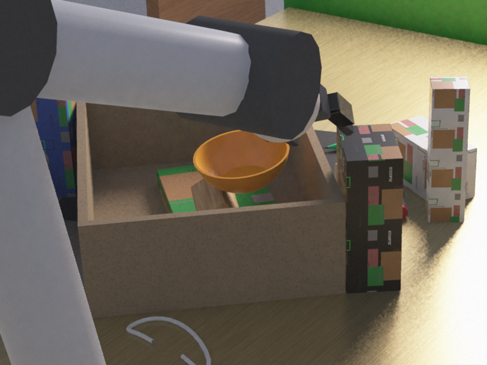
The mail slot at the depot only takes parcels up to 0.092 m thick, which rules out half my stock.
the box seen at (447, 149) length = 0.19 m.
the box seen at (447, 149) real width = 0.05 m.
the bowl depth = 1.58 m.
